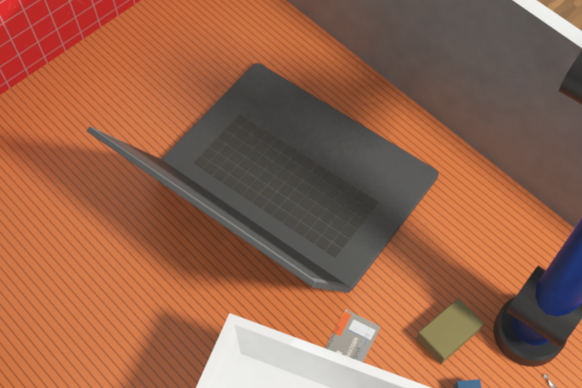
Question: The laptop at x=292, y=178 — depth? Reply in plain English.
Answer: Its depth is about 46.8 inches.

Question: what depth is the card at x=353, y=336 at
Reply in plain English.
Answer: About 42.6 inches from the camera.

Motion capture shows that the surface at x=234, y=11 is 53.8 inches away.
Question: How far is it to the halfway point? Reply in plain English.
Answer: Going by the figure you gave, it's 26.9 inches.

